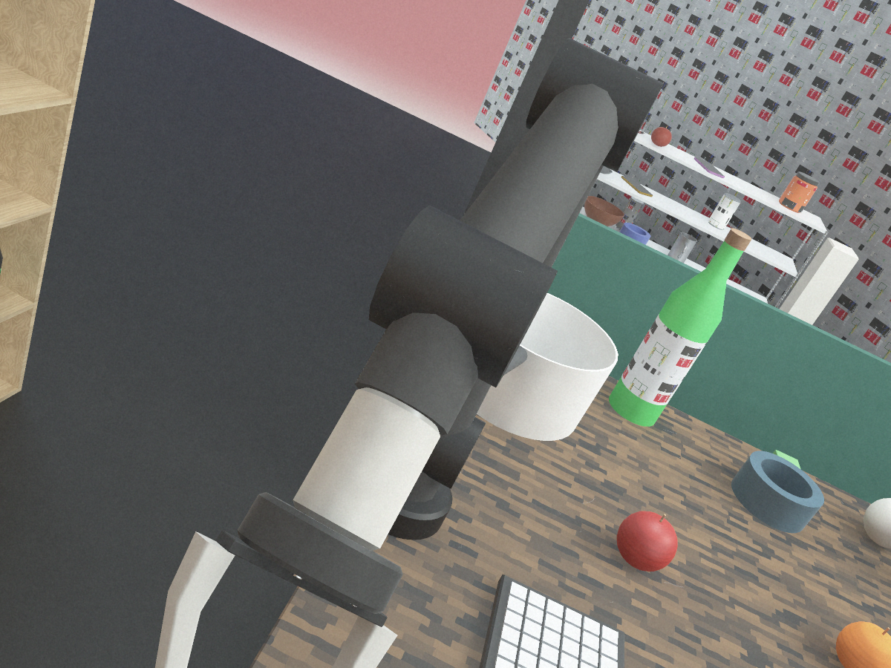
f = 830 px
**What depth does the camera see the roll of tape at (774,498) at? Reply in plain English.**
About 1086 millimeters from the camera.

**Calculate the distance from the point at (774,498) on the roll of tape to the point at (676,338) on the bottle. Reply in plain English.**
Looks like 243 millimeters.

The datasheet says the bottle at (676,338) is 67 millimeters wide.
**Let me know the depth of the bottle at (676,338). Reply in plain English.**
1030 millimeters from the camera.

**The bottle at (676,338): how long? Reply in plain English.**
279 millimeters end to end.

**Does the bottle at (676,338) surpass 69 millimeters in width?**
No.

